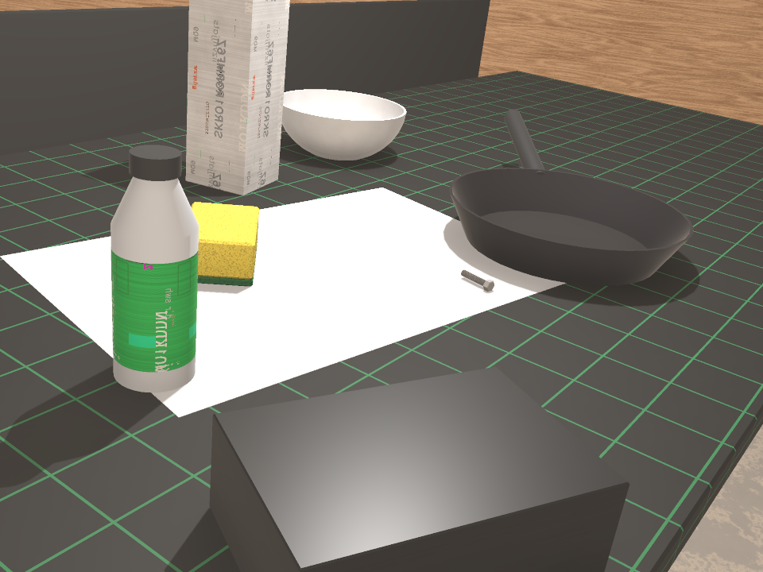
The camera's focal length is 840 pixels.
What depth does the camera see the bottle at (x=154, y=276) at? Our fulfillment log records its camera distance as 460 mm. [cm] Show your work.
Depth ≈ 46.0 cm (from the question)
Answer: 46.0 cm
